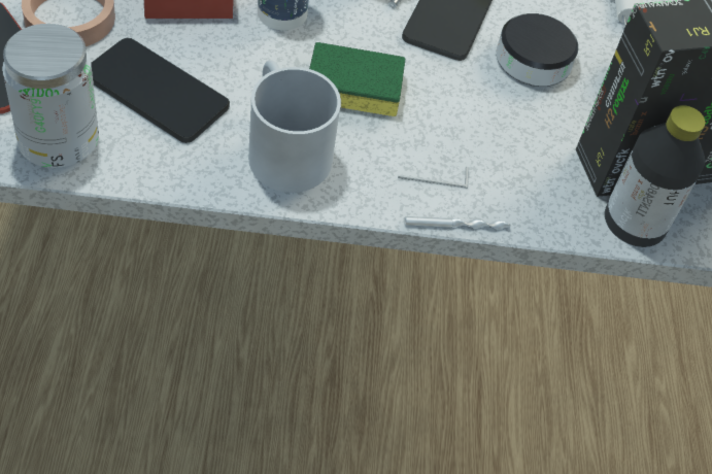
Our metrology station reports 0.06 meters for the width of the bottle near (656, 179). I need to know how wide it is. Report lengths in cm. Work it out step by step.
Actual size ≈ 6.0 cm (as stated)
No estimate is needed, so the answer is 6.0 cm.
